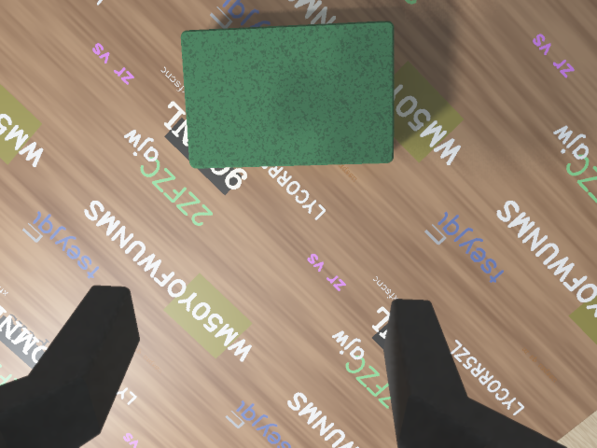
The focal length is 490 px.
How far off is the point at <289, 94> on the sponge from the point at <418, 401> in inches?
The 3D distance between the point at <289, 94> on the sponge and the point at <418, 401> comes to 7.1 inches.
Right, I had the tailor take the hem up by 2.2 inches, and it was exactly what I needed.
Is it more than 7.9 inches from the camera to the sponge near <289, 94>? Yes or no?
yes
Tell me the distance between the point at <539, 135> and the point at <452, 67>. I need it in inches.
A string stretched from the point at <539, 135> to the point at <452, 67> would measure 2.4 inches.
